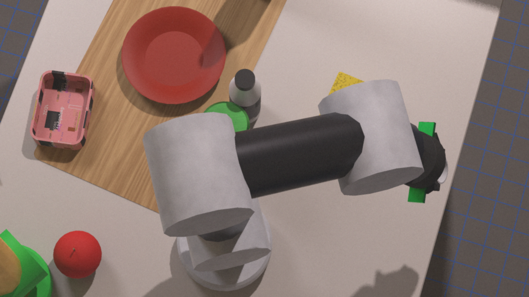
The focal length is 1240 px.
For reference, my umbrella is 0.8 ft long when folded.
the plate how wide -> Just about 0.5 ft.
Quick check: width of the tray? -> It measures about 0.3 ft.
